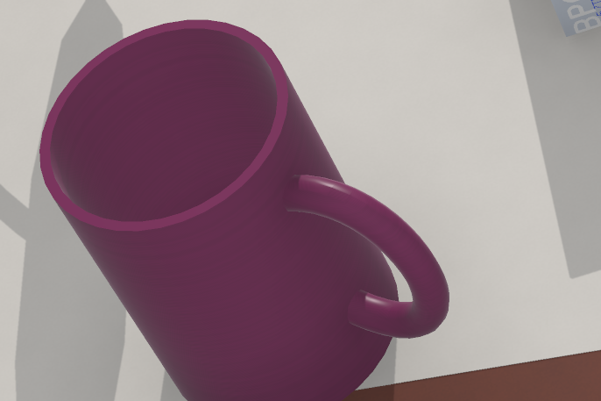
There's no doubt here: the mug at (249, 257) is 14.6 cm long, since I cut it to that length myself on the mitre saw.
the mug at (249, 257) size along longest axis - 14.6 cm.
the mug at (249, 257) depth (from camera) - 109.5 cm.
